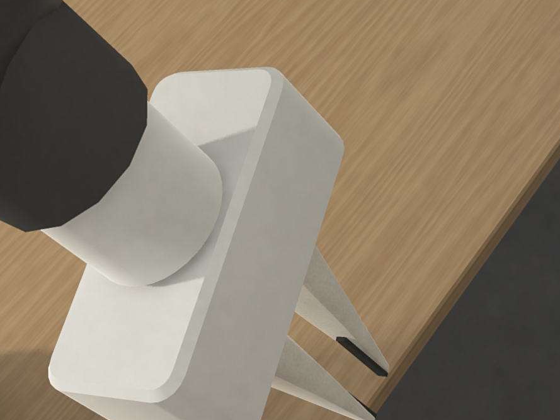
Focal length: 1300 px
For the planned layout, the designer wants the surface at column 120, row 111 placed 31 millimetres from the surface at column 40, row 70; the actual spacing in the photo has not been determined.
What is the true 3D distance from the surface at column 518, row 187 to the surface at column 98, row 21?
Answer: 352 millimetres
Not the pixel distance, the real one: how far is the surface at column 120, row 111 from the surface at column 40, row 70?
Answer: 29 millimetres
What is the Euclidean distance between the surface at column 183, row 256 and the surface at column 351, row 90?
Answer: 604 millimetres
